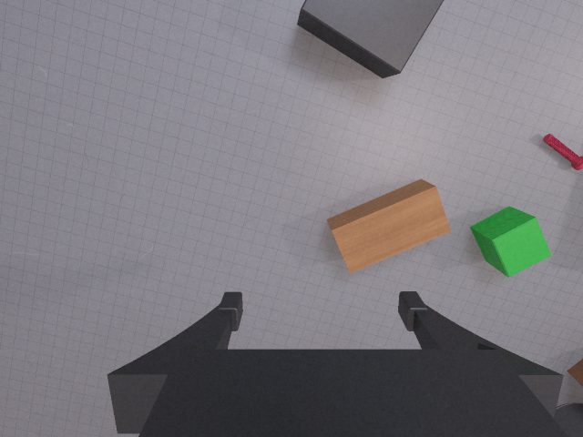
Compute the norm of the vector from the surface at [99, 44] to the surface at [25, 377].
The straight-line distance between the surface at [99, 44] and the surface at [25, 377] is 25.6cm.

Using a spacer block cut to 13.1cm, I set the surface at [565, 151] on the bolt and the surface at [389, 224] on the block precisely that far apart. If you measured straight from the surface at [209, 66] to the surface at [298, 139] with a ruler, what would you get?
The straight-line distance between the surface at [209, 66] and the surface at [298, 139] is 7.2cm.

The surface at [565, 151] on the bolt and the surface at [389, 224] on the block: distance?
A straight line from the surface at [565, 151] on the bolt to the surface at [389, 224] on the block would be 13.1cm long.

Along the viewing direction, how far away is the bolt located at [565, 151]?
The bolt located at [565, 151] has a depth from the camera of 25.7cm.

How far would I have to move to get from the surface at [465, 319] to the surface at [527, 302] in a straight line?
In the real scene, the surface at [465, 319] and the surface at [527, 302] are separated by 4.9cm, point to point.

